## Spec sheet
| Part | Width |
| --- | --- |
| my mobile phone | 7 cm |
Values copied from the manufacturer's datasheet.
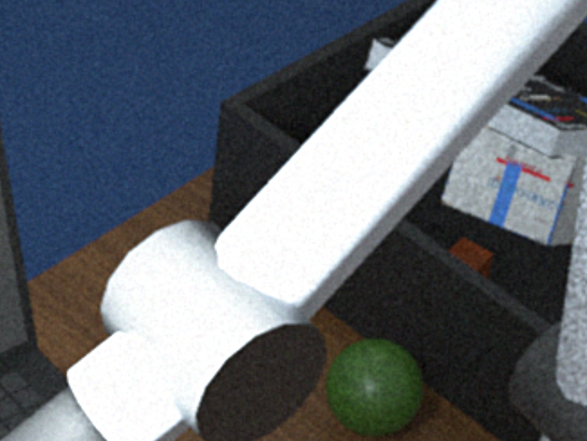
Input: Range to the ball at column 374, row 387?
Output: Its depth is about 193 cm.
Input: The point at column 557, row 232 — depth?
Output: Its depth is about 201 cm.
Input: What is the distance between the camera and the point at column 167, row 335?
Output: About 135 cm from the camera.
